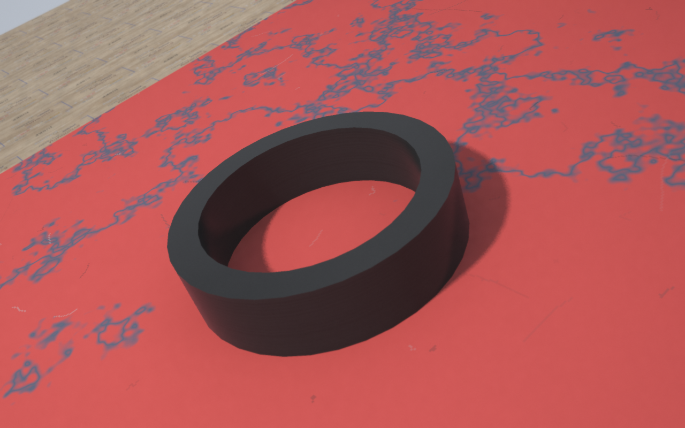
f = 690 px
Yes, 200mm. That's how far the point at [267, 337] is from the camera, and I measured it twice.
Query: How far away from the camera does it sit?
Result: 200mm
